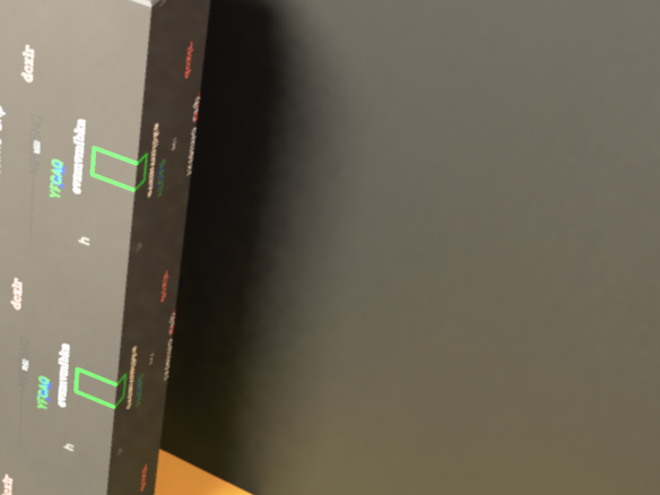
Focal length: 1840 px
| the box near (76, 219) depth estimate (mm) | 467 |
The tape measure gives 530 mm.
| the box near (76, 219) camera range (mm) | 530 |
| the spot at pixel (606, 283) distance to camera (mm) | 533 |
